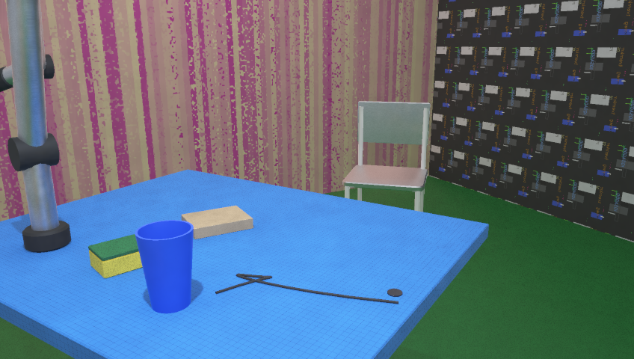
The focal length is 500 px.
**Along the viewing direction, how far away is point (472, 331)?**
~210.6 cm.

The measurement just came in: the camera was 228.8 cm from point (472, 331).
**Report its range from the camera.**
228.8 cm.

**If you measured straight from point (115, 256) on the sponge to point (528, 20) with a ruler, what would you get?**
~376.3 cm.

